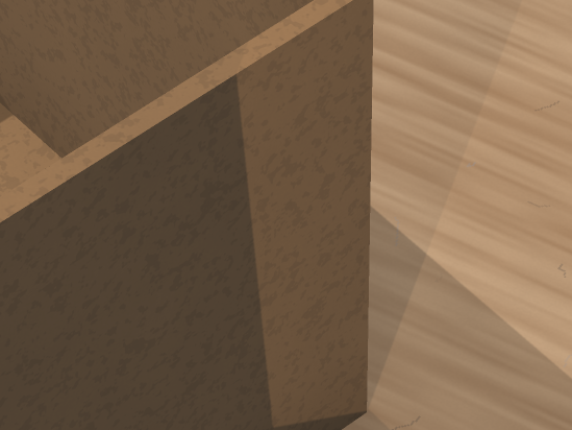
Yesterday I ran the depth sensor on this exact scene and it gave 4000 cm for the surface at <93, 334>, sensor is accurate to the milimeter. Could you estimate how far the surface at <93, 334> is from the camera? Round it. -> I think there's been a mix-up: it looks like 107 cm, not 4000 cm.
